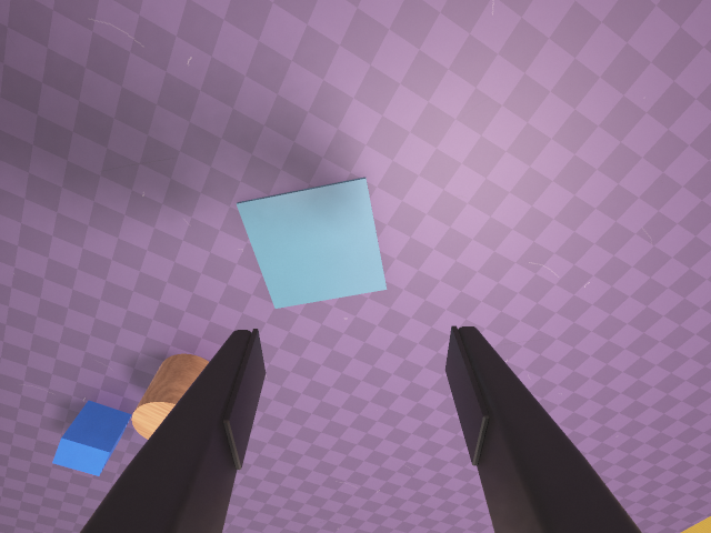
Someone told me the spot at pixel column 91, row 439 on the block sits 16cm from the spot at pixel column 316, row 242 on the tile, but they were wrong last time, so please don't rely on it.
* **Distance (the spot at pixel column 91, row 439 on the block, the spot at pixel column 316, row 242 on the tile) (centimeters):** 19
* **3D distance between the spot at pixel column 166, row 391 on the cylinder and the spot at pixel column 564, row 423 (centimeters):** 26
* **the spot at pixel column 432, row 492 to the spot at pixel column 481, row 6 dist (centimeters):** 33
